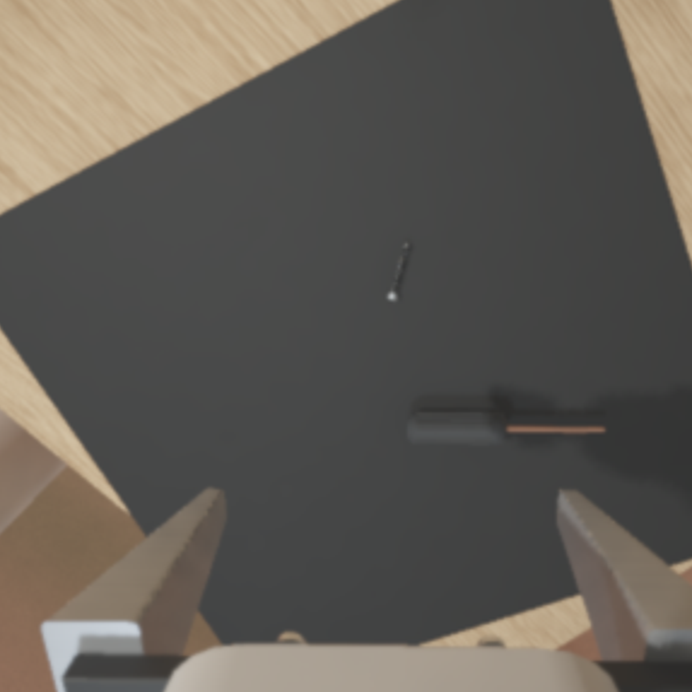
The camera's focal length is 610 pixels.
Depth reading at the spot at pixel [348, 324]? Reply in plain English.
Estimated at 363 millimetres.
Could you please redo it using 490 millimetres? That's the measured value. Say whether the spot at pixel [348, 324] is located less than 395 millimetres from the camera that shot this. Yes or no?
No.
